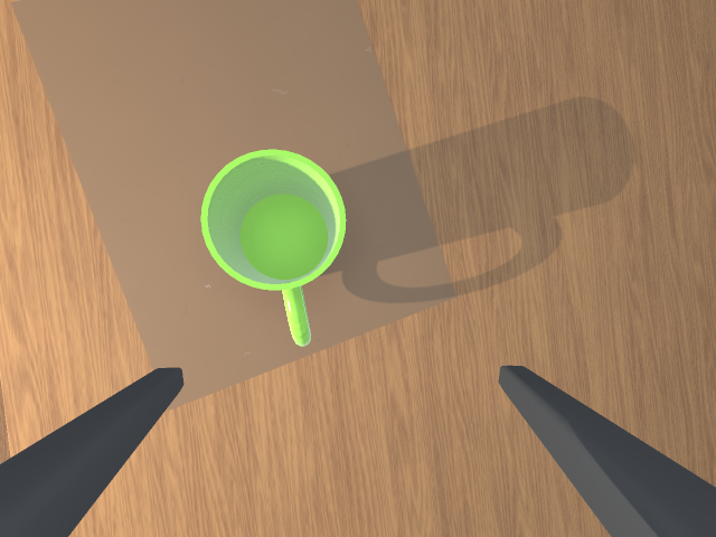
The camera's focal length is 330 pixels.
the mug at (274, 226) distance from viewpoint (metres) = 0.24
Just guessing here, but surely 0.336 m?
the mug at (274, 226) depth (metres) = 0.24
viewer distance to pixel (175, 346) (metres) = 0.232
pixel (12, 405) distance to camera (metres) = 0.216
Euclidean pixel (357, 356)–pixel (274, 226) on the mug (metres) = 0.116
